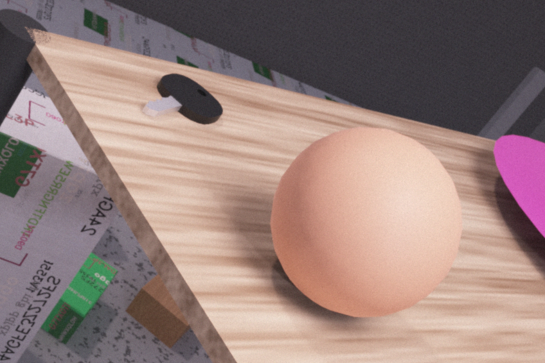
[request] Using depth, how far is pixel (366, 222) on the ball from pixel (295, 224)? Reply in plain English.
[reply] roughly 0.021 metres
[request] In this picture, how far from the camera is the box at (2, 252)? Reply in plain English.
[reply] 0.577 metres, roughly.
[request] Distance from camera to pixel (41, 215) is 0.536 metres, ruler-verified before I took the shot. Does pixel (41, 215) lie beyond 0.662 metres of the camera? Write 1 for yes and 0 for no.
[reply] 0
